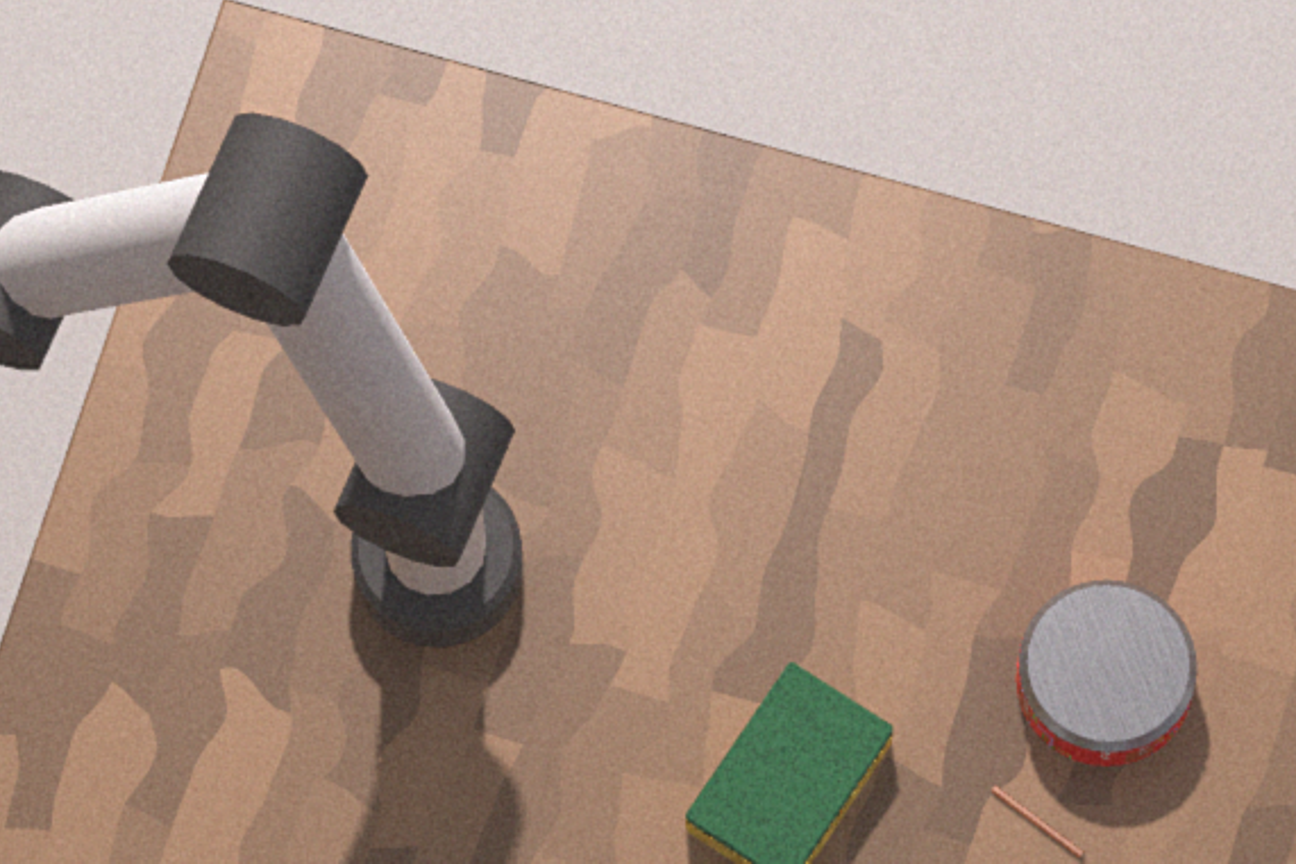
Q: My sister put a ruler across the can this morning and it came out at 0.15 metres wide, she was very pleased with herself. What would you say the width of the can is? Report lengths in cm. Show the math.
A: True size = 15.0 cm (your figure)
So the width is 15.0 cm.
